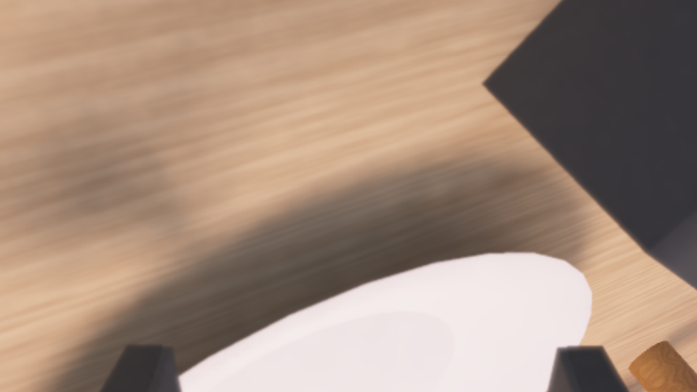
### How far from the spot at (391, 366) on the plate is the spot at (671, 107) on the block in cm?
14

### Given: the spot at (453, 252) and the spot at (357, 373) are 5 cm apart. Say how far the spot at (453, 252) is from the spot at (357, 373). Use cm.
5

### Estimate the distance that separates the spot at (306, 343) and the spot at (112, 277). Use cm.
6

